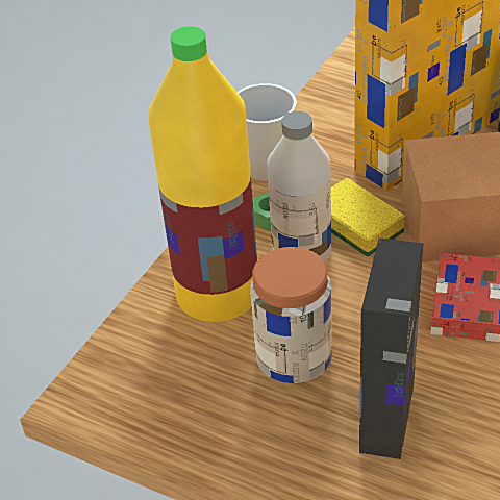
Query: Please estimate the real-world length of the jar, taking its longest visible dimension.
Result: approx. 13.2 centimetres
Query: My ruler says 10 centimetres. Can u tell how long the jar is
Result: 10 centimetres
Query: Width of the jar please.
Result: approx. 5.4 centimetres
